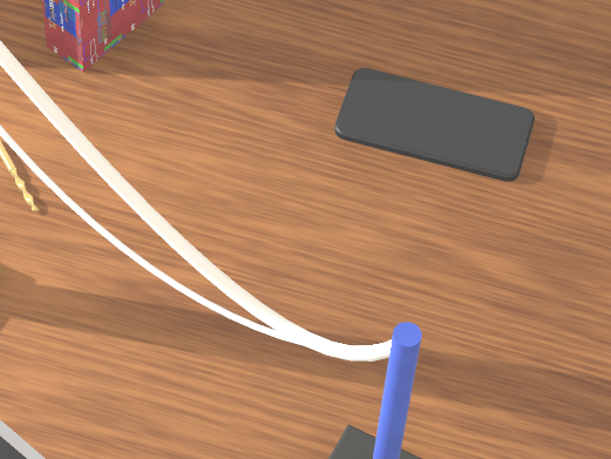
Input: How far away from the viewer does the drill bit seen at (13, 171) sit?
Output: 1.43 m
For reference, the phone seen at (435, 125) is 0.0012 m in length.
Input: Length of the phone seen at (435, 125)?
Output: About 0.14 m, going by the photo. Is 0.0012 m a typo?
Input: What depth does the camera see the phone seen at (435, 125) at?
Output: 1.46 m
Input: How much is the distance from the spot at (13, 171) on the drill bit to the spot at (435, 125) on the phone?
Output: 0.32 m
